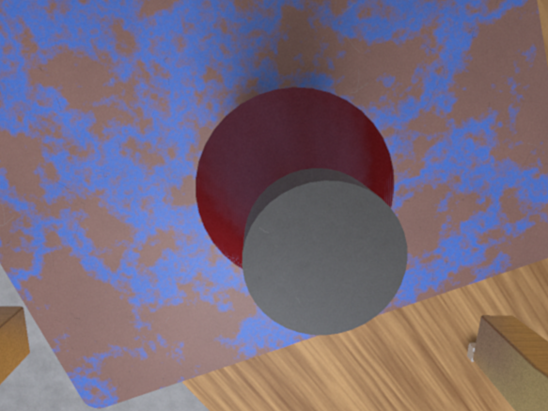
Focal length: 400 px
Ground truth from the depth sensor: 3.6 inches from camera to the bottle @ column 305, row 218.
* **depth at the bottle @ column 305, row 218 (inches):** 3.6
